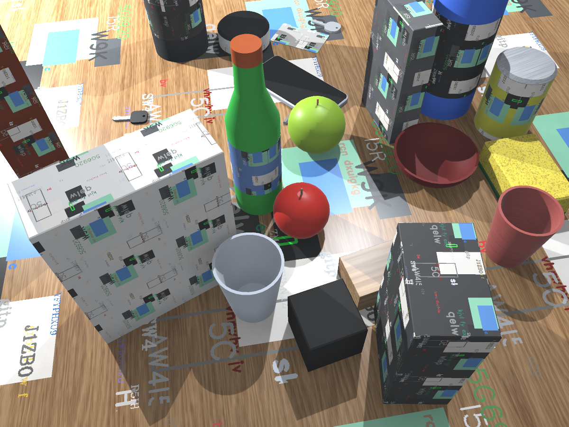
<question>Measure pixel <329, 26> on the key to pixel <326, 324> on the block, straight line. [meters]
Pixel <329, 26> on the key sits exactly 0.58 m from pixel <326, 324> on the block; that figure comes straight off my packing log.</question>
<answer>0.58 m</answer>
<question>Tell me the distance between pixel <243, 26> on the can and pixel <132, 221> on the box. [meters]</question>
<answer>0.507 m</answer>
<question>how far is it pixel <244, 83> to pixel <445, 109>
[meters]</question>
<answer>0.355 m</answer>
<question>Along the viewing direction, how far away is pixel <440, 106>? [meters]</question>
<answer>0.732 m</answer>
